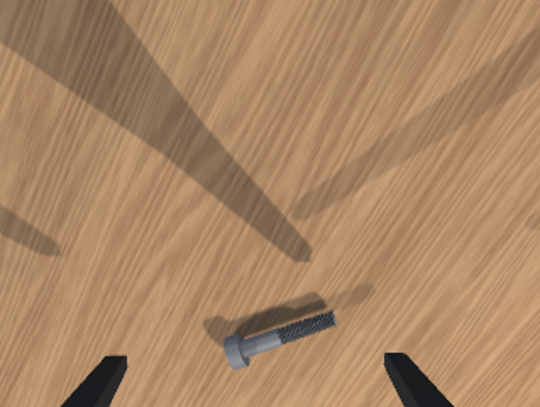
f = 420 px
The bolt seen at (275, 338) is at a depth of 176 mm.
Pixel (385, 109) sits 164 mm from the camera.
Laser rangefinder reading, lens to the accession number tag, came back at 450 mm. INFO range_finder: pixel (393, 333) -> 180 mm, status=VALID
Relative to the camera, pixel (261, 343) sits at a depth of 169 mm.
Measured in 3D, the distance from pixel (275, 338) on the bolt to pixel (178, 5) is 130 mm.
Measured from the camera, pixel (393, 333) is 180 mm away.
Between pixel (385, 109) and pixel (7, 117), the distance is 142 mm.
